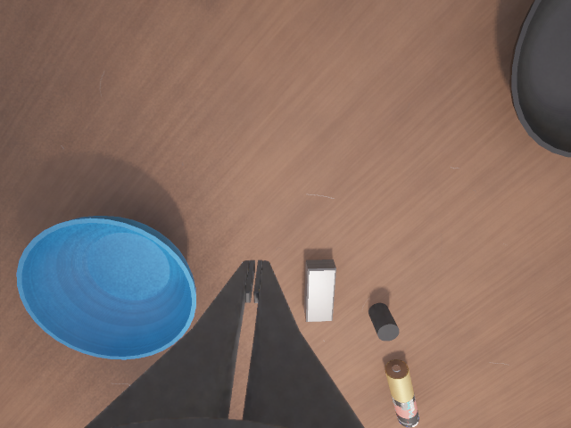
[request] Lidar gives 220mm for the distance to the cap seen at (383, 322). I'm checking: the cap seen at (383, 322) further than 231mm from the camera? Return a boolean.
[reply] False
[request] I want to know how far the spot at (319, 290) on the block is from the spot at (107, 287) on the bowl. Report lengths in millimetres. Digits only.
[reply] 140
